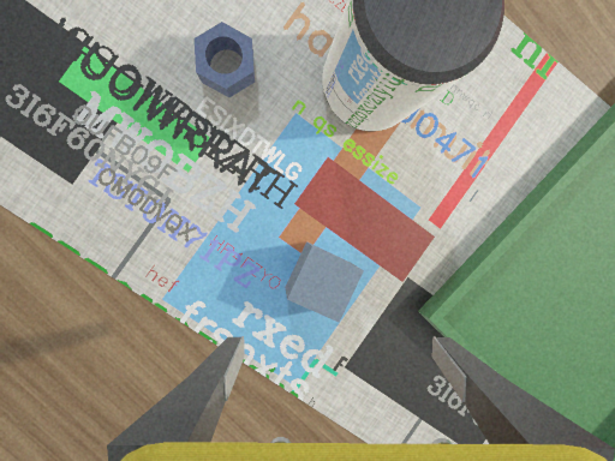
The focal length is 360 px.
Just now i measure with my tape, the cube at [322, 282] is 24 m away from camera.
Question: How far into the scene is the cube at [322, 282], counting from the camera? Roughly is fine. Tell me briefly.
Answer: It looks closer to 24 cm, so I'd double-check that 24 m.

